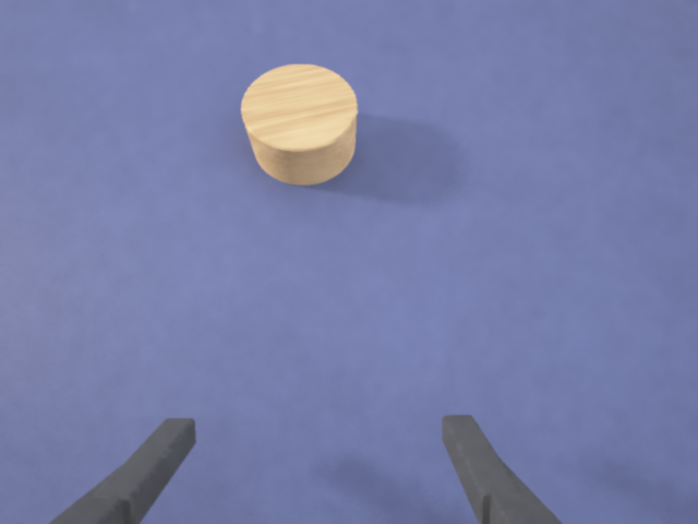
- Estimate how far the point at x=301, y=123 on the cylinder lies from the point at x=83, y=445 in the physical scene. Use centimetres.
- 15 centimetres.
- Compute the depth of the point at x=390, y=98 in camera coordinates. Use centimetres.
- 19.4 centimetres.
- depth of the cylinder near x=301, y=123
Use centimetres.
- 15.2 centimetres.
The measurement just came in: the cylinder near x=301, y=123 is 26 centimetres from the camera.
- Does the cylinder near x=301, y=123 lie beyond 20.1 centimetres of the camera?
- Yes.
